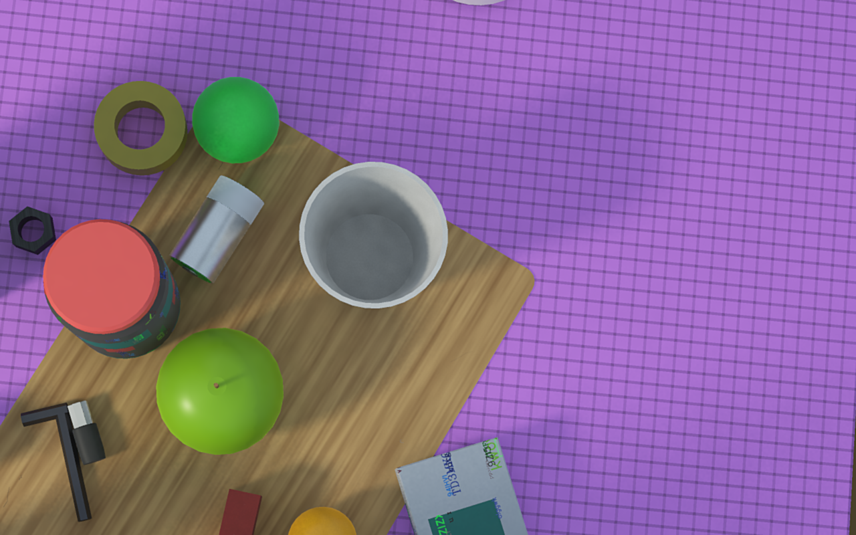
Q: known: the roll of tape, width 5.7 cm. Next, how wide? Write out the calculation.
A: Physical size = 5.7 cm (from the question)
No estimate is needed, so the answer is 5.7 cm.
